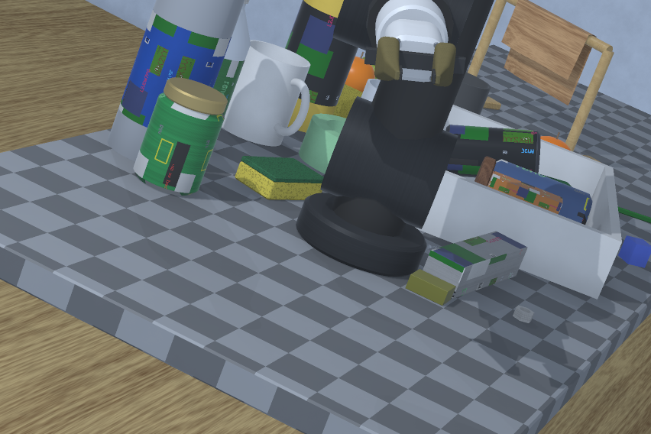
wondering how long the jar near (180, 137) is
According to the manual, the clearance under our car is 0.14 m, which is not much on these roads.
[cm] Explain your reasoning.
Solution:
Depth: about 184.3 cm
Opposite edges: (161, 191), (200, 82)
Span in the image = sqrt((200 - 161)^2 + (191 - 82)^2) = 116 px
Focal length: about 1780 px
Actual span = depth * span in the image / focal length = 184.3 * 116 / 1780 = 12.0 cm
